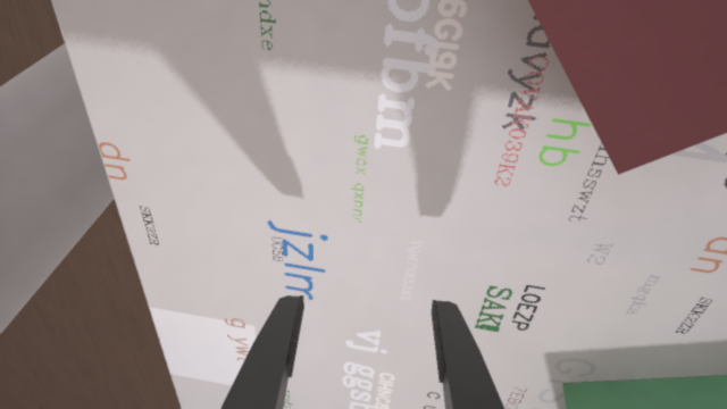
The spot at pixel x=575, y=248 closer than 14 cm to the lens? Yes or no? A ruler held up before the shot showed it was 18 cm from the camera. No.
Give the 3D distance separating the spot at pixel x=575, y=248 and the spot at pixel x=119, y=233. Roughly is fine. I get 140 cm.
